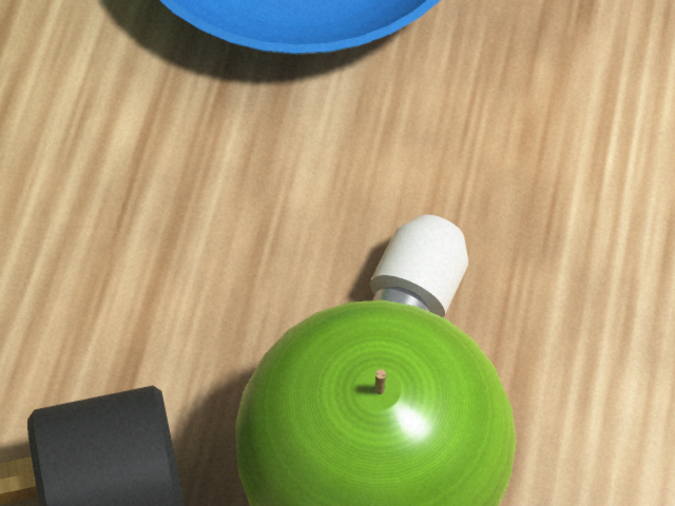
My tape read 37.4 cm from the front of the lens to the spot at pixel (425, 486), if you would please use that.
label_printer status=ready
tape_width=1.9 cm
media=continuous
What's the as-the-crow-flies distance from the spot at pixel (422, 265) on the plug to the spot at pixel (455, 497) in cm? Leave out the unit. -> 7.3
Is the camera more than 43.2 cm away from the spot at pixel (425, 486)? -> No.
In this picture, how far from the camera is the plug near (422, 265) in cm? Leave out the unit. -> 43.3
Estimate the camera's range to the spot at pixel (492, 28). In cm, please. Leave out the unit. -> 48.8
